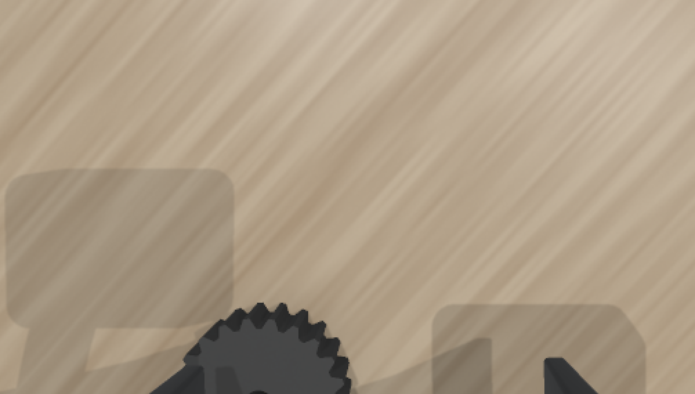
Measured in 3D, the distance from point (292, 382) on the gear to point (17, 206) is 85 millimetres.
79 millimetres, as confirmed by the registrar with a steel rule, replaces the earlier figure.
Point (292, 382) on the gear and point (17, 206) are 79 millimetres apart.
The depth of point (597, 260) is 164 millimetres.
